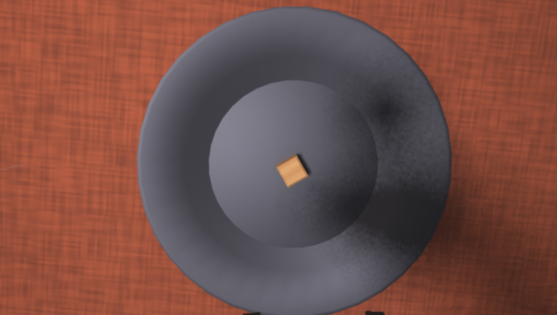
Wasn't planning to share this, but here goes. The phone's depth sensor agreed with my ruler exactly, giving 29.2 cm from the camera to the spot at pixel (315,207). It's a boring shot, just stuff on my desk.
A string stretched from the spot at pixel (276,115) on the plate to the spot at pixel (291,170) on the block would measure 4.7 cm.
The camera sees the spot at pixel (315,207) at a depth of 29.2 cm.
